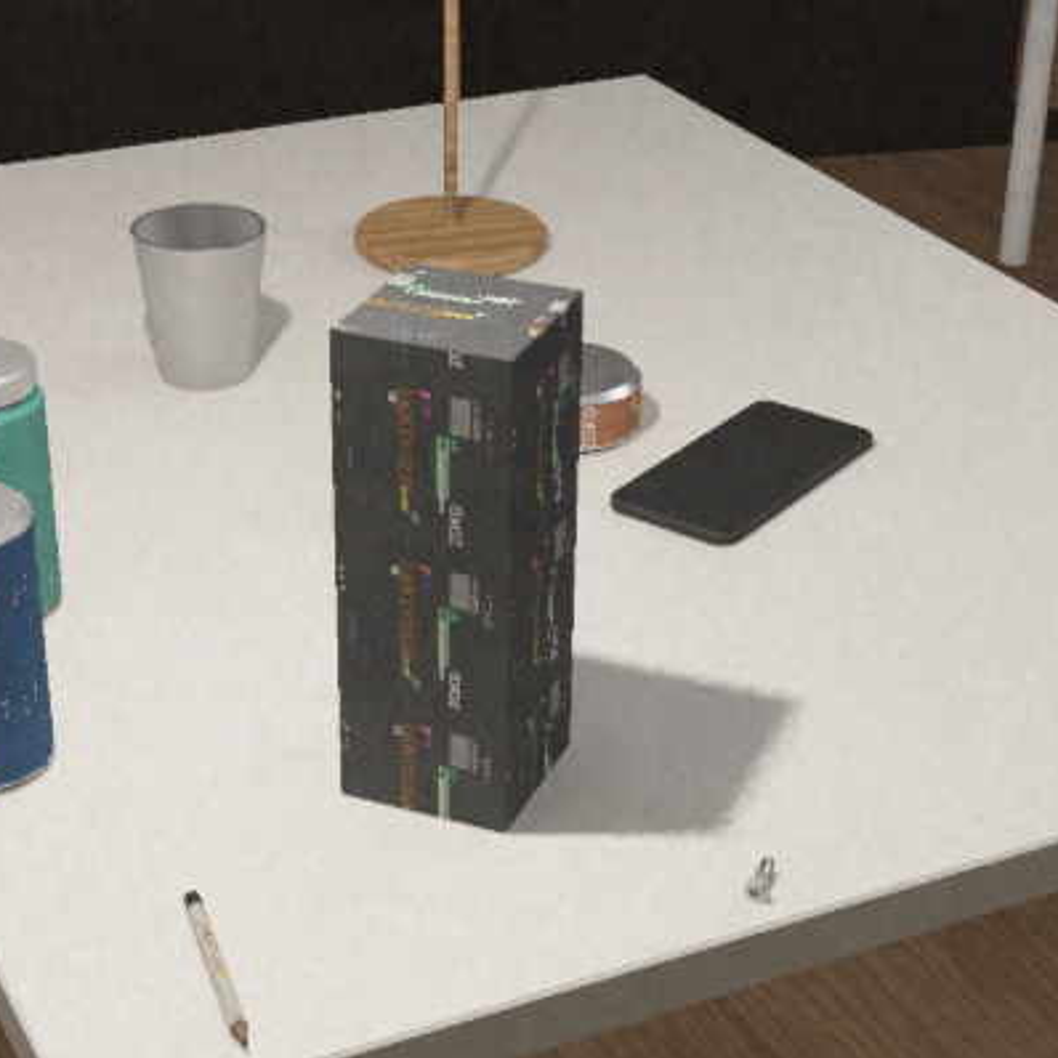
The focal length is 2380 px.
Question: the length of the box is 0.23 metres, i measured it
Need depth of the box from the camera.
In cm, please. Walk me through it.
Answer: True size = 23.0 cm, as given
Edge pixels: (441, 818), (458, 273)
Size in the image = √((458 - 441)² + (818 - 273)²) = 545 px
Distance = focal length · true size / size in the image = 2380 · 23.0 / 545 = 100.4 cm
